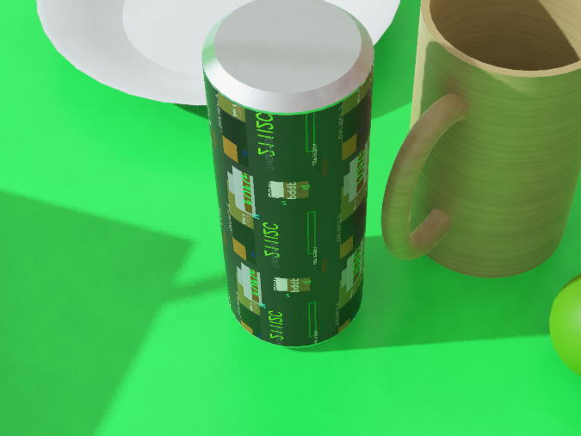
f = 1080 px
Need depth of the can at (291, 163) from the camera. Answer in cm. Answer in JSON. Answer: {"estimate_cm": 33.2}
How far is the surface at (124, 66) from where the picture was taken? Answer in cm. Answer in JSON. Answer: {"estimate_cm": 50.2}
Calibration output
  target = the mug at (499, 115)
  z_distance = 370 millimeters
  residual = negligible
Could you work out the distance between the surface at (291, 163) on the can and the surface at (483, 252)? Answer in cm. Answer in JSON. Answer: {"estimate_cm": 12.4}
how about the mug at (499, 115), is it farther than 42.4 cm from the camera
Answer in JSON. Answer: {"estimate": false}
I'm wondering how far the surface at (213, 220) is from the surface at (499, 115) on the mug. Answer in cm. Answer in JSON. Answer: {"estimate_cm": 14.5}
